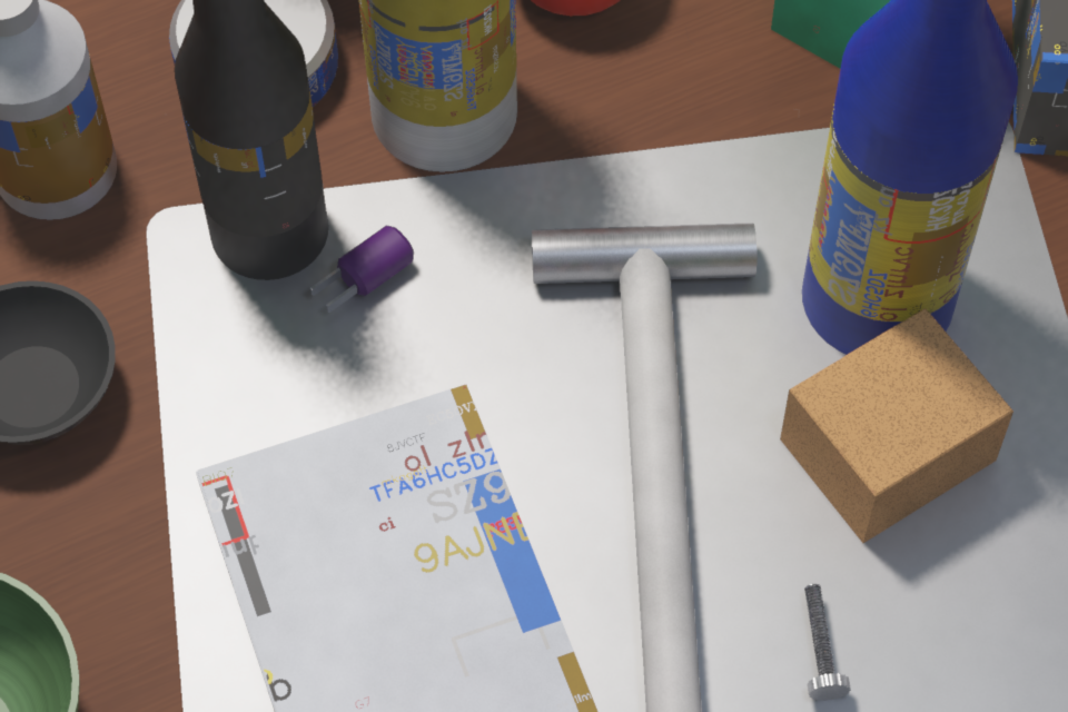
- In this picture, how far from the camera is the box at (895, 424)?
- 112.1 cm
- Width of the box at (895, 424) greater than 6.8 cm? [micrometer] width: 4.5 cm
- No
